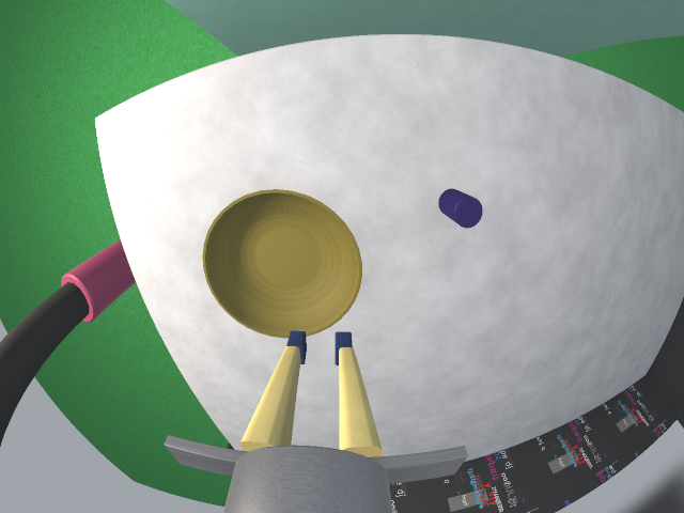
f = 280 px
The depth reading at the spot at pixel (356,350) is 35.2 centimetres.
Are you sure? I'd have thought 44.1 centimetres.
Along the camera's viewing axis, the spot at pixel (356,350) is 35.2 centimetres out.
